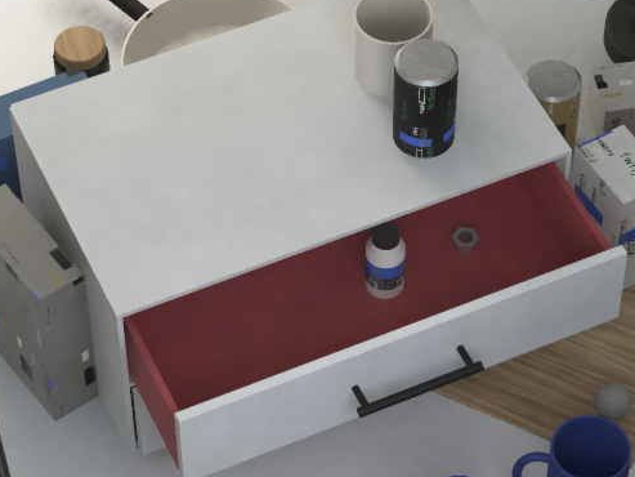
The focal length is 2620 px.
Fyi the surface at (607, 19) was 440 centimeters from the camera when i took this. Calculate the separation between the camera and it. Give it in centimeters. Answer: 440
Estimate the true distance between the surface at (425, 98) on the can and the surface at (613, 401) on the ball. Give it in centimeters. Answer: 56
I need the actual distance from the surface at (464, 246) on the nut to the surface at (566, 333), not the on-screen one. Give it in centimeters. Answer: 21
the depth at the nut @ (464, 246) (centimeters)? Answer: 390
